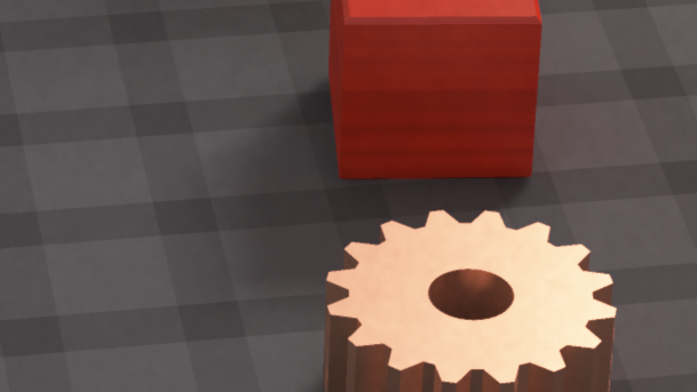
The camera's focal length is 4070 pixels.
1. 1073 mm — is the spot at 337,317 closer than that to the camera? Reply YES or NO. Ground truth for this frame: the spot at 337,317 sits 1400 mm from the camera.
NO
